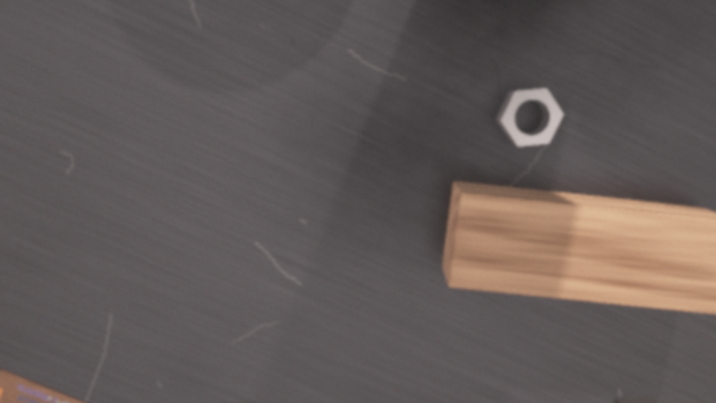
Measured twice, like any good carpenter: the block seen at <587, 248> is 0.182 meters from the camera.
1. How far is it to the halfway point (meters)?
That would be 0.091 meters.
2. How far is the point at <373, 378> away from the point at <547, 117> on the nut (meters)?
Straight line: 0.107 meters.
